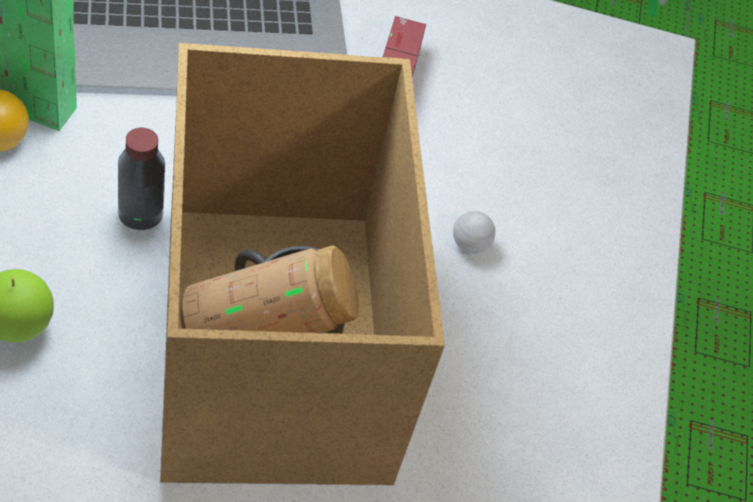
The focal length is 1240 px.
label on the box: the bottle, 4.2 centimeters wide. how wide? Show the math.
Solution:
Actual span = 4.2 cm (as stated)
Answer: 4.2 cm
